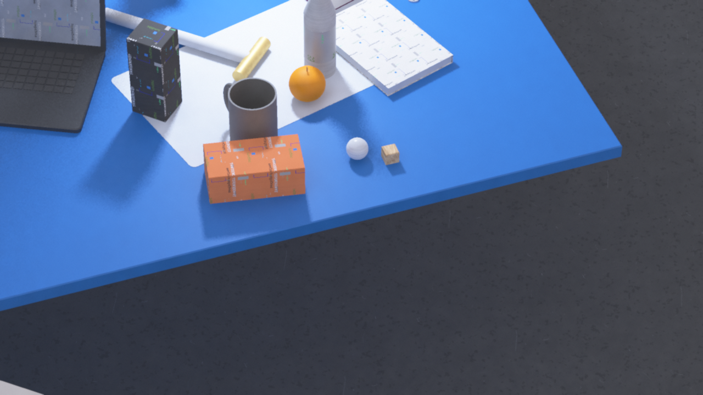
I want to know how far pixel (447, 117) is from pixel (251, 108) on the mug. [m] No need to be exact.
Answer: Around 0.4 metres, point to point.
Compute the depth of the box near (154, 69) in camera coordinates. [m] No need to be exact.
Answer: It's roughly 4 metres from the lens.
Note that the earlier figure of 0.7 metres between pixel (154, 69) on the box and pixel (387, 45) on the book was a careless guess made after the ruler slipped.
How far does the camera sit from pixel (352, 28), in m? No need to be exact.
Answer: Roughly 4.2 metres.
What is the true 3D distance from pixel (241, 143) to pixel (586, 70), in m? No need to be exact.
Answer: Around 1.5 metres, point to point.
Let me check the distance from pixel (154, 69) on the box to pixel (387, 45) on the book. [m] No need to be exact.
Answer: It comes to 0.5 metres.
